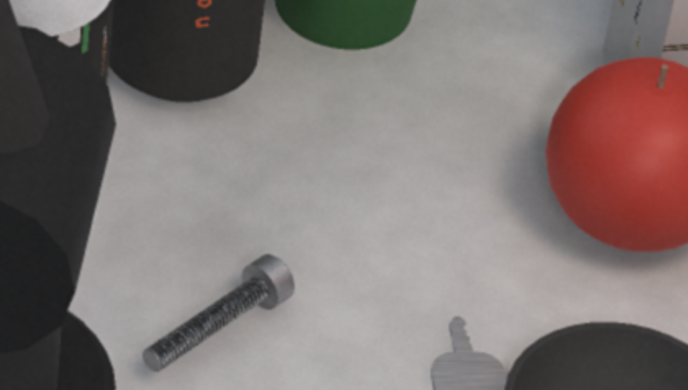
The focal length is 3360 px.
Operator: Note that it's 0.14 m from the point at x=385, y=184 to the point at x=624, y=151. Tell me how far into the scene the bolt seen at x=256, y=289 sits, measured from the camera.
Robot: Approx. 1.62 m
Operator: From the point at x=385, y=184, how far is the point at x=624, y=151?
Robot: 0.14 m
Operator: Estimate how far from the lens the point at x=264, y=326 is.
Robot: Approx. 1.63 m
